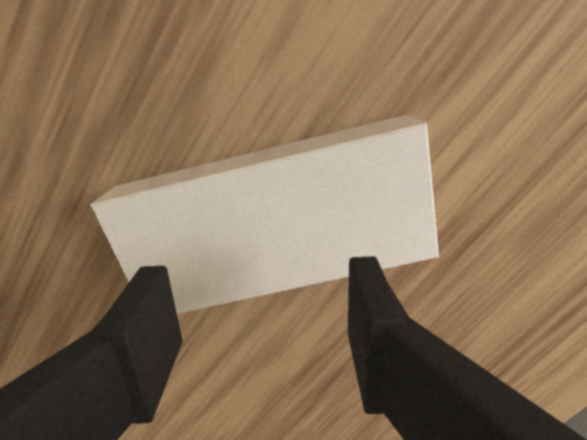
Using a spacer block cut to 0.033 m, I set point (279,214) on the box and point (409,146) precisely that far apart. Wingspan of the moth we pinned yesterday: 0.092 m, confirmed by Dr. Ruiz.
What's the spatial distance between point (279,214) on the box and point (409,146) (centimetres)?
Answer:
3.3
